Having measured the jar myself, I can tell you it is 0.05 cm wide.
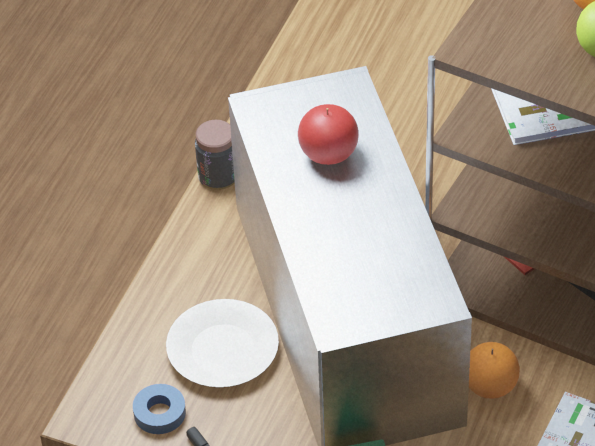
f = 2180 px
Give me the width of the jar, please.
I think there's been a mix-up: it looks like 0.05 m, not 0.05 cm.
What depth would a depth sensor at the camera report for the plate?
2.98 m
